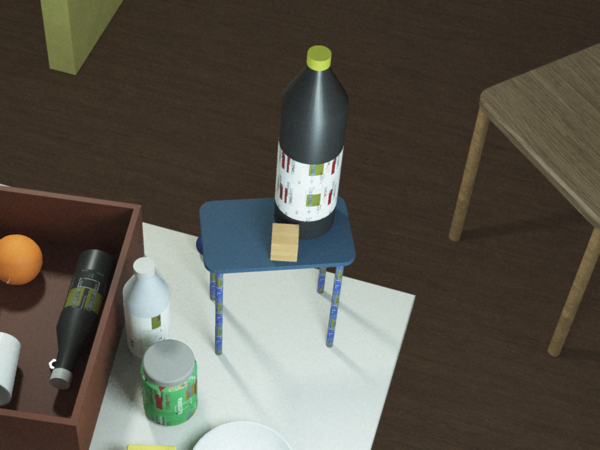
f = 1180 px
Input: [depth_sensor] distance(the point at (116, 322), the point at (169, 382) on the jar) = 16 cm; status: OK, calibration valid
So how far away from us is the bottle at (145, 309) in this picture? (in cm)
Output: 153 cm
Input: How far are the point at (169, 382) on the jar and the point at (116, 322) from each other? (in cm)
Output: 16 cm
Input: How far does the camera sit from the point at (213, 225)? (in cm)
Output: 154 cm
